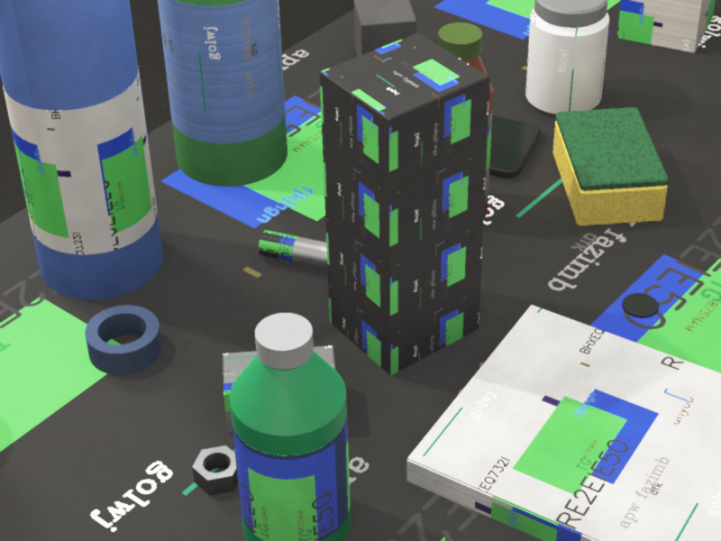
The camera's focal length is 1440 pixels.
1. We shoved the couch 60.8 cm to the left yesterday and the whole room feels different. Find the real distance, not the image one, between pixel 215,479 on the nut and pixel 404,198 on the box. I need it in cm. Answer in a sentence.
Measured in 3D, the distance from pixel 215,479 on the nut to pixel 404,198 on the box is 20 cm.
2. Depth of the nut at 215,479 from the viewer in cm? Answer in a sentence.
Seen from the camera, the nut at 215,479 lies at a depth of 85 cm.
